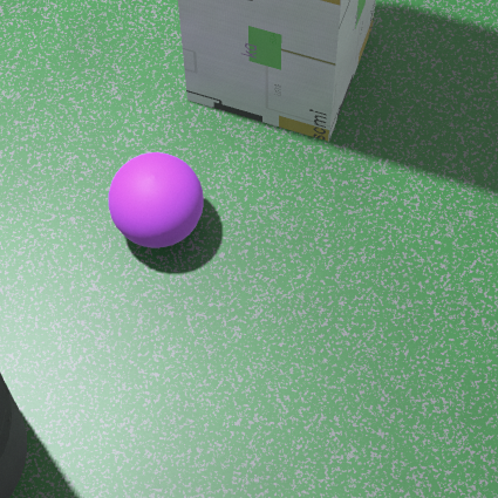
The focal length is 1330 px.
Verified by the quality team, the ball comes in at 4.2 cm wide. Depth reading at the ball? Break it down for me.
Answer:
True size = 4.2 cm, as given
Endpoints: (122, 233), (189, 166)
Size in pixels = √((189 − 122)² + (233 − 166)²) = 95 px
Distance = focal length × true size ÷ size in pixels = 1330 × 4.2 ÷ 95 = 58.8 cm
